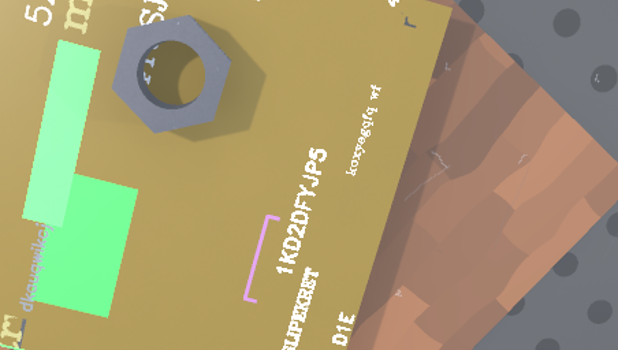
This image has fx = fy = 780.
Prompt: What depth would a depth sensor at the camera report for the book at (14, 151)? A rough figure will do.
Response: About 20 centimetres.

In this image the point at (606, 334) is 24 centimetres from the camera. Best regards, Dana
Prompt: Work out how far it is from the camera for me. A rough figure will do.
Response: It's 24 centimetres away.

